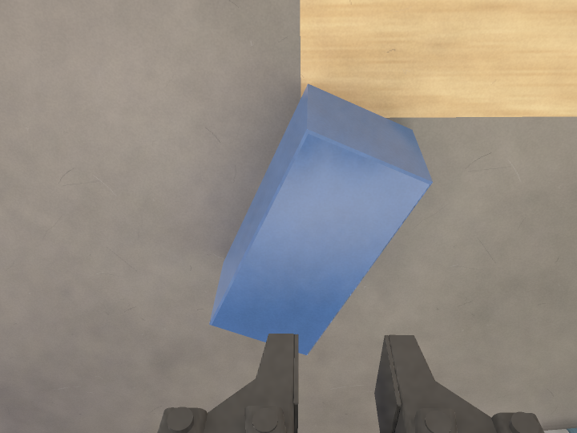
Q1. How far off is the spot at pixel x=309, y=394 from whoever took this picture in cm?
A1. Close to 27 centimetres.

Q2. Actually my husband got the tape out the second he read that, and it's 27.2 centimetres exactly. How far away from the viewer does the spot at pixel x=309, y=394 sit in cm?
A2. According to the information above, 27.2 centimetres.

